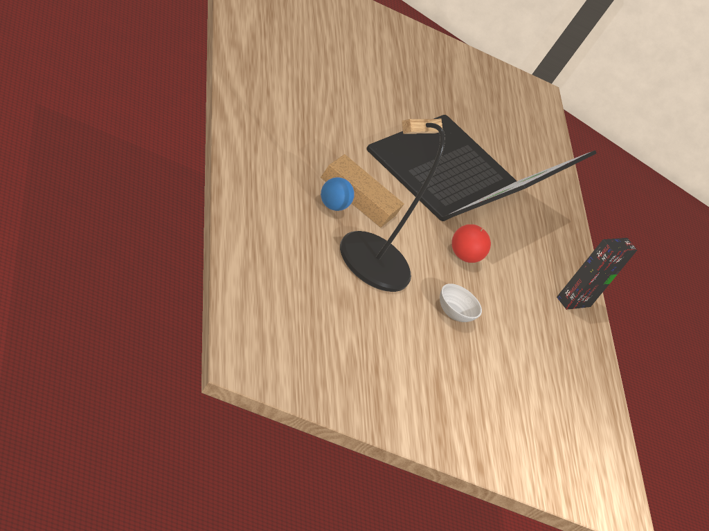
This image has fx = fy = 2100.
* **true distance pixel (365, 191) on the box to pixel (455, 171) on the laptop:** 0.36 meters.
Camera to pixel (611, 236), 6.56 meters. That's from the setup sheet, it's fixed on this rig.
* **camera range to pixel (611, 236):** 6.56 meters.
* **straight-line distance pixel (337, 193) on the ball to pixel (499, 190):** 0.5 meters.
